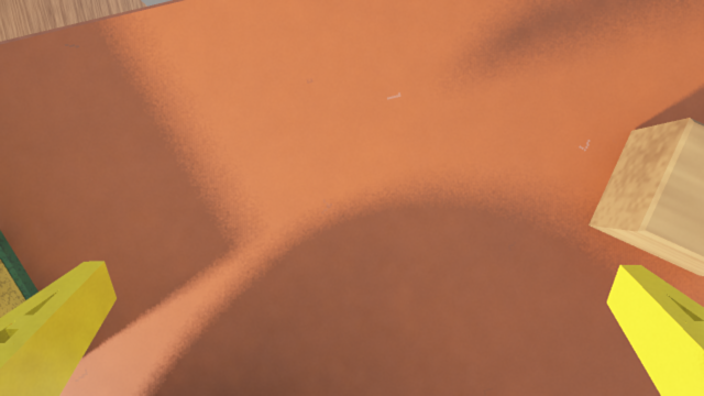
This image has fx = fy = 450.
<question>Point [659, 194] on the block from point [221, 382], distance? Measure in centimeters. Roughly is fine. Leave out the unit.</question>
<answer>14</answer>
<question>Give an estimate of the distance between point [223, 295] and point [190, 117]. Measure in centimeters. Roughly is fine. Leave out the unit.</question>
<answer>6</answer>
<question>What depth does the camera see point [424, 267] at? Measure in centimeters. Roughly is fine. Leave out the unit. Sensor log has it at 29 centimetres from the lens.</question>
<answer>29</answer>
